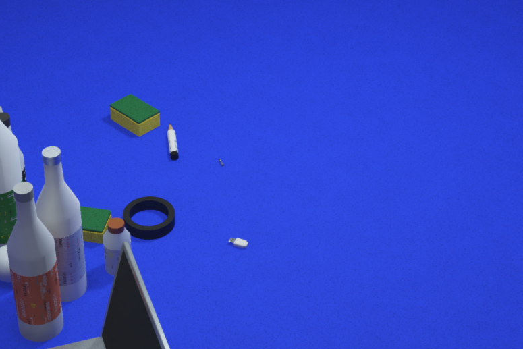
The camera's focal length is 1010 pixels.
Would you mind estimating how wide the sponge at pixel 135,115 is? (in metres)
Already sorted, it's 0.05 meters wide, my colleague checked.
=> 0.05 meters.
